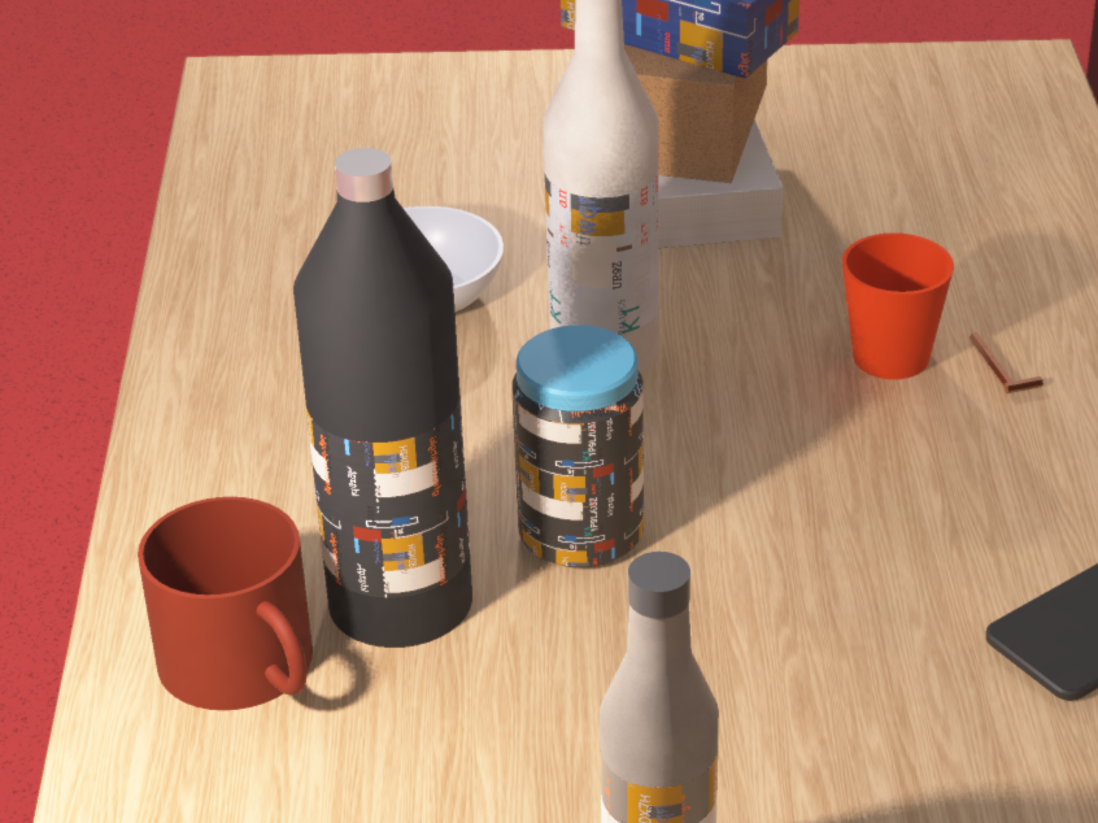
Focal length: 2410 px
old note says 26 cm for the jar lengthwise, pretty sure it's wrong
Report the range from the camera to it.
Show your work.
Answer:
True size ≈ 15.1 cm
Opposite edges: (577, 325), (577, 566)
Size in the image = 566 - 325 = 241 px
Distance from the camera = focal length × true size / size in the image = 2410 × 15.1 / 241 = 151.0 cm
